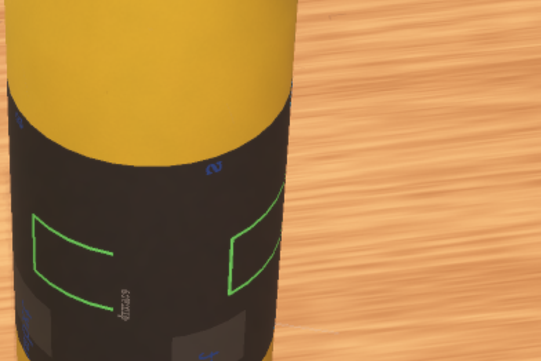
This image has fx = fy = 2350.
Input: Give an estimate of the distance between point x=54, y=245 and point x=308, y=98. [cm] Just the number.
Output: 18
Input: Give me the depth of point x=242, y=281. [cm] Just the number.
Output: 50.7
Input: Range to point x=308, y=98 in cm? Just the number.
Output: 66.3
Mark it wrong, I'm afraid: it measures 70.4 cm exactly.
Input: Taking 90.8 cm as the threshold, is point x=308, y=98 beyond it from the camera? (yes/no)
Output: No
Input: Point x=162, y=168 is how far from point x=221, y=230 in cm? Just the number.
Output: 2.7
